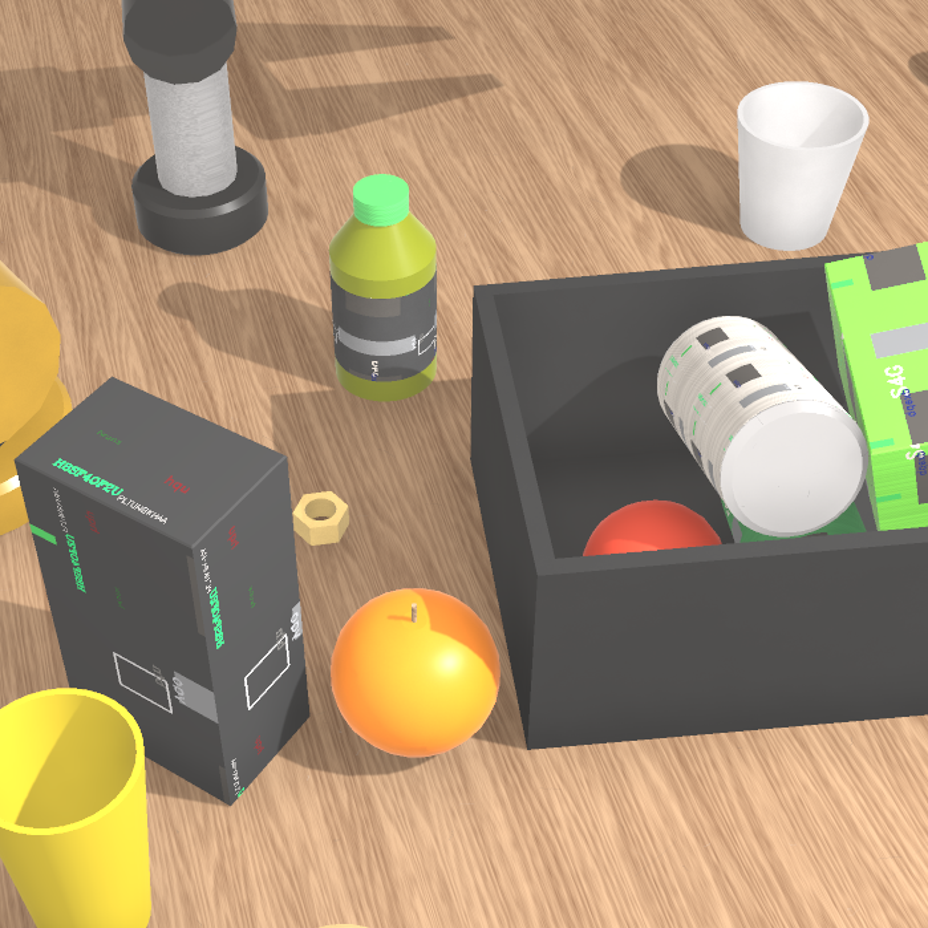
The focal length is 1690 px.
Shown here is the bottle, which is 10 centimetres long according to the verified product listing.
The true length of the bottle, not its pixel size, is 10 centimetres.
